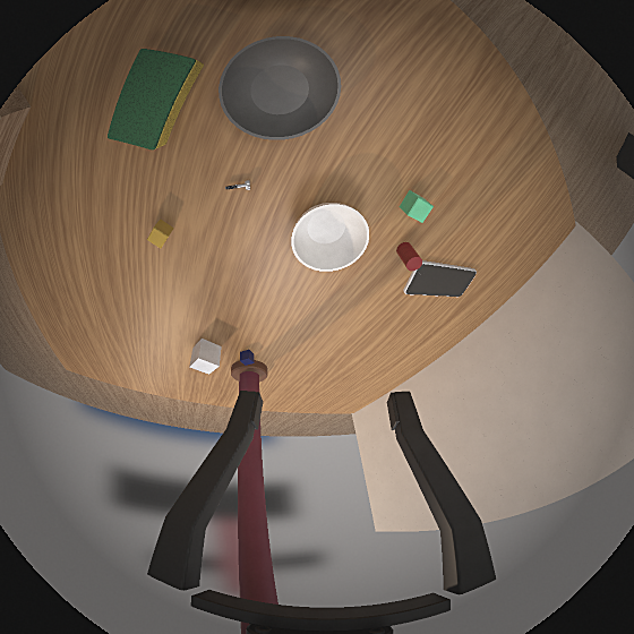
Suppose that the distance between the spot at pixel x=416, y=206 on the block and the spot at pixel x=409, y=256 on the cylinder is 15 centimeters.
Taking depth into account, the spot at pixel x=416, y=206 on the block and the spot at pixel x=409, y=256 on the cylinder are 15 centimeters apart.
